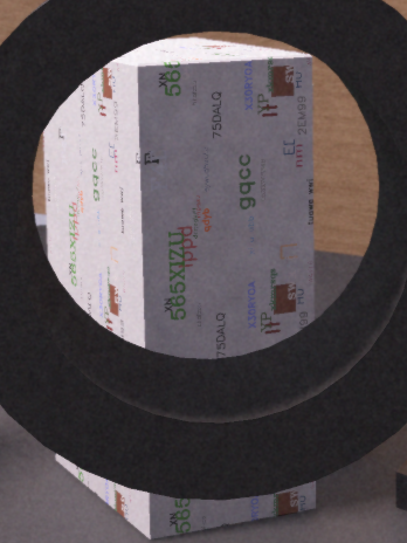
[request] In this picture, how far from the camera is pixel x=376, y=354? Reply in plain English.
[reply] Looks like 32.4 centimetres.
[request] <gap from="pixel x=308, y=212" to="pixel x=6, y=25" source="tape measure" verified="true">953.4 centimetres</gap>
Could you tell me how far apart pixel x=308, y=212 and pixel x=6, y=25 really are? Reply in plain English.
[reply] No need to estimate: it's 953.4 centimetres.
